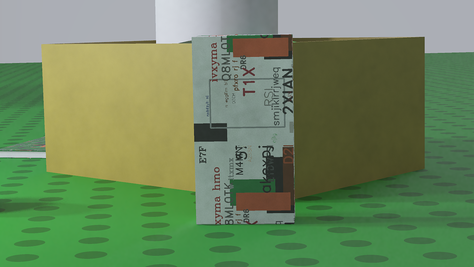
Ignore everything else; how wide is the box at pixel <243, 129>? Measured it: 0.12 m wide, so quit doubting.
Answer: 0.12 m
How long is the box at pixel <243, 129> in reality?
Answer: 0.229 m
